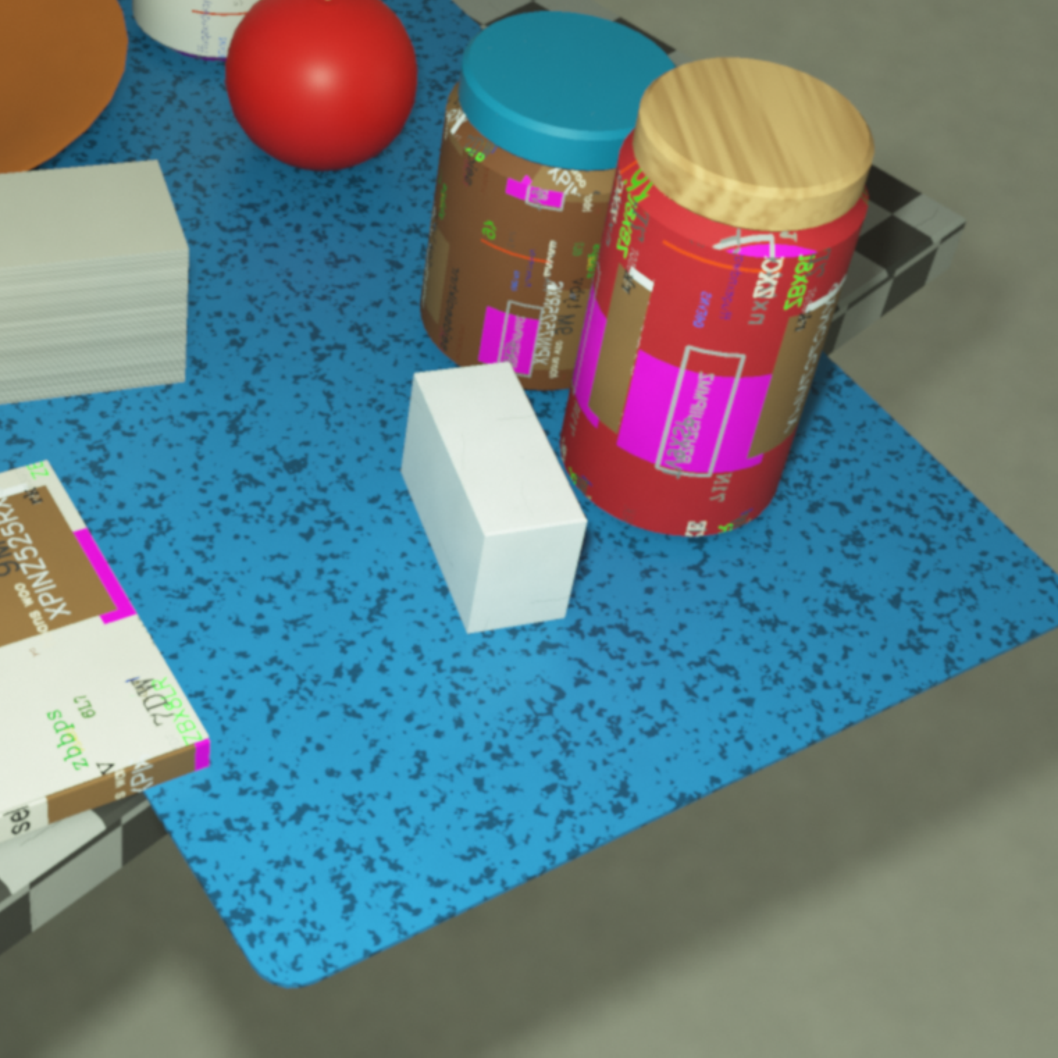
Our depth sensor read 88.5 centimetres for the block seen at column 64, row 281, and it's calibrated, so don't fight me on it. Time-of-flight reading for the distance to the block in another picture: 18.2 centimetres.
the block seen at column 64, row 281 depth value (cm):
88.5
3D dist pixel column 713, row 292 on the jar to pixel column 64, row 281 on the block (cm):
28.6
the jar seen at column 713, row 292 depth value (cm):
80.6
